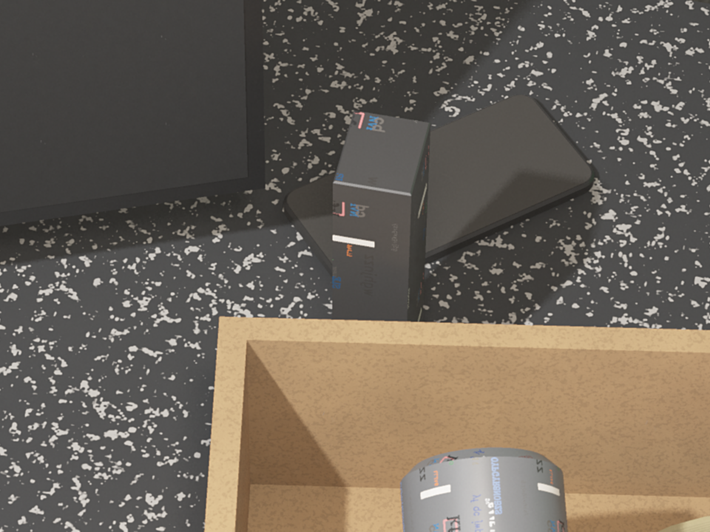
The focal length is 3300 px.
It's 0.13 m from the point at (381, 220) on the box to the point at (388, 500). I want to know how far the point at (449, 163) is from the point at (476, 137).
0.02 m.
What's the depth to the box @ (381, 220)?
1.18 m.
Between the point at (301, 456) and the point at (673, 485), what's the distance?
0.14 m.
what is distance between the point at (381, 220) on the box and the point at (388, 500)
0.13 m.
